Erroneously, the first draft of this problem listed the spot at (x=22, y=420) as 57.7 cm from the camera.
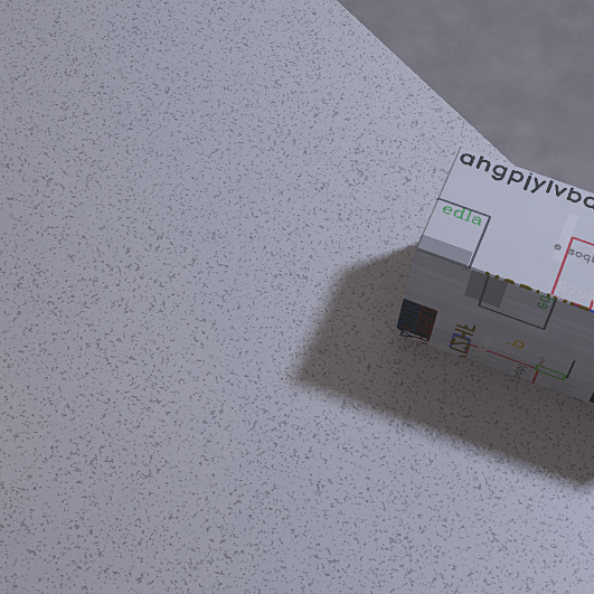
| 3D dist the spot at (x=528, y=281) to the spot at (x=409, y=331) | 7.4 cm. |
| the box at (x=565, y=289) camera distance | 61.5 cm. |
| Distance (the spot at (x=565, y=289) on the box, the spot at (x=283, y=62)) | 22.4 cm. |
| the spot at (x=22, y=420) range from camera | 63.6 cm. |
